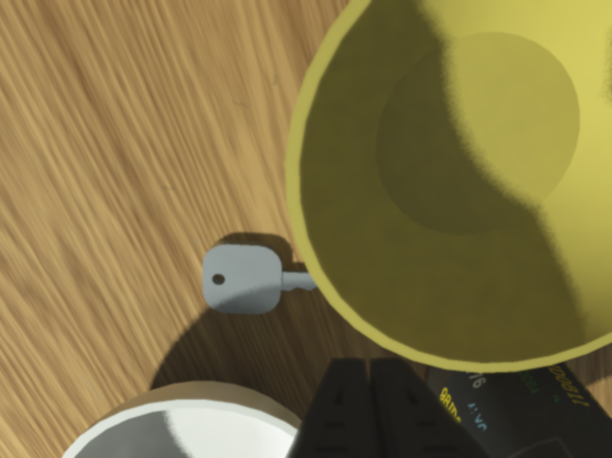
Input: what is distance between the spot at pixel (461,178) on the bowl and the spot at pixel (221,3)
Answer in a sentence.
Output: The 3D distance between the spot at pixel (461,178) on the bowl and the spot at pixel (221,3) comes to 8 cm.
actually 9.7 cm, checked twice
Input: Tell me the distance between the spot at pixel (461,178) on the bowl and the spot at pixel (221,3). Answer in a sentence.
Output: The direct distance between the spot at pixel (461,178) on the bowl and the spot at pixel (221,3) works out to 9.7 cm.
